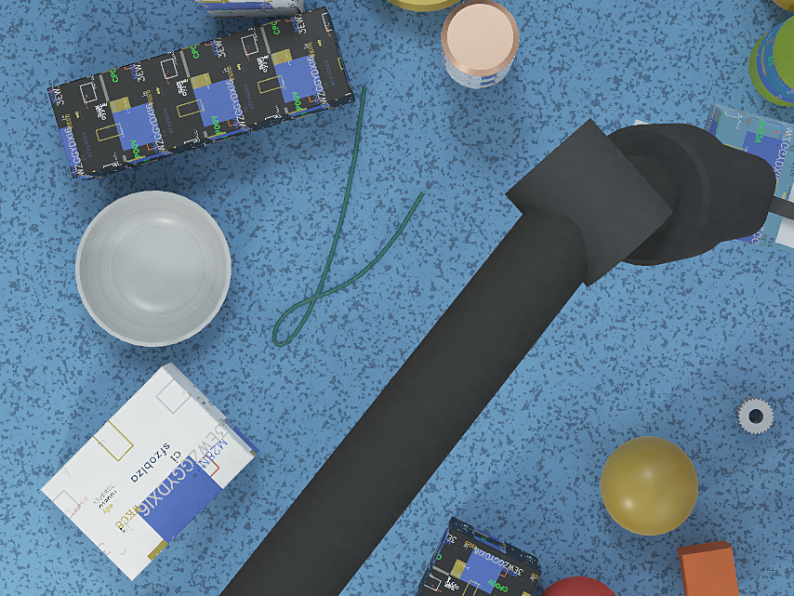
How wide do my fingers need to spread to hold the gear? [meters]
0.03 m
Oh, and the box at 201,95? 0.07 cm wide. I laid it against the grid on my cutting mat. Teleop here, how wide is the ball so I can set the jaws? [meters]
0.07 m
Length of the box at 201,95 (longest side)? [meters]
0.21 m
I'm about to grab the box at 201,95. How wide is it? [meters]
I think there's been a mix-up: it looks like 0.07 m, not 0.07 cm.
